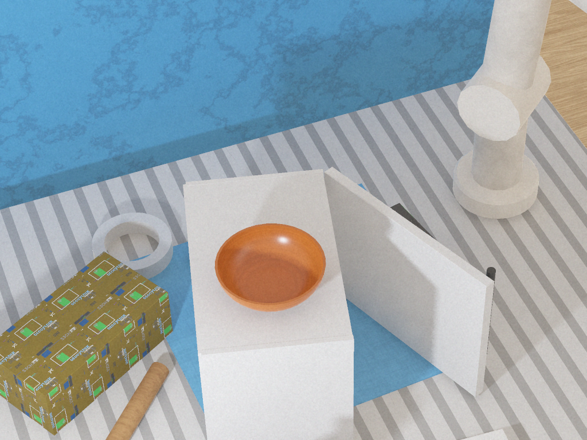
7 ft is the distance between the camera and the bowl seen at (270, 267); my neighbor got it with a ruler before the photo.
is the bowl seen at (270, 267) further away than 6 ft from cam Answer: Yes.
